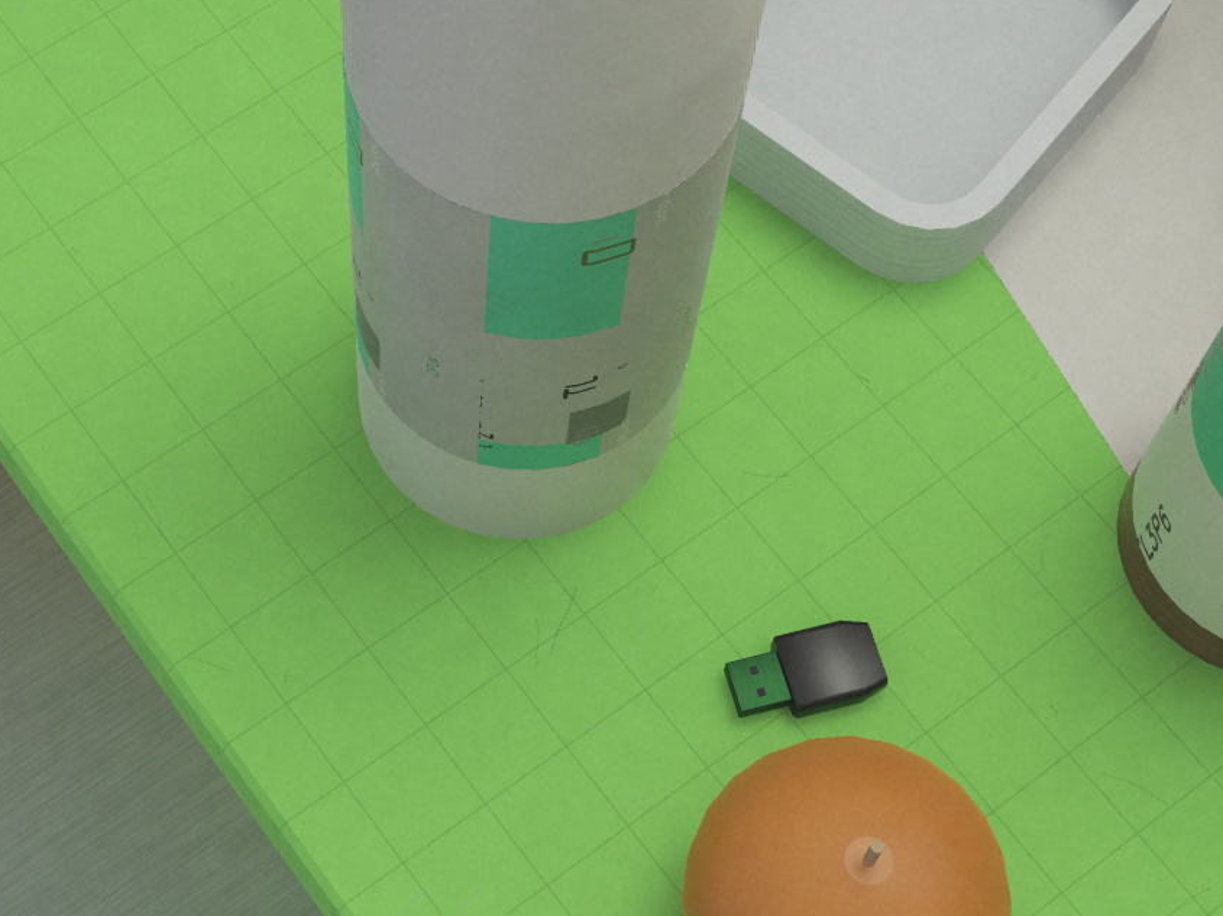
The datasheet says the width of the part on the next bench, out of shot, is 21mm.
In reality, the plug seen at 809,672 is 19mm wide.
